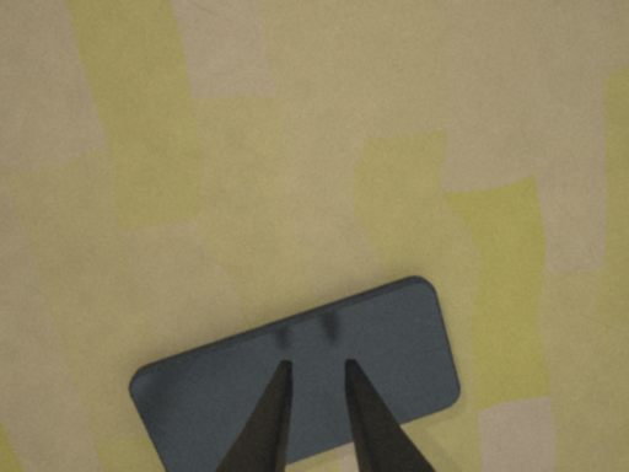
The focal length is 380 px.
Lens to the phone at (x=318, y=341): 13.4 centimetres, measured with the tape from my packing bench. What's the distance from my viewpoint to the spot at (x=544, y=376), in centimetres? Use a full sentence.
The camera is separated from the spot at (x=544, y=376) by 15.3 centimetres.
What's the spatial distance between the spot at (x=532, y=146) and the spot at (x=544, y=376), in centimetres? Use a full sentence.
From the spot at (x=532, y=146) to the spot at (x=544, y=376) it is 9.1 centimetres.
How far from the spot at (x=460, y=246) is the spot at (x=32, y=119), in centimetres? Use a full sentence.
As the crow flies, the spot at (x=32, y=119) to the spot at (x=460, y=246) is 14.7 centimetres.
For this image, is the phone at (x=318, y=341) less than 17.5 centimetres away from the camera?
yes
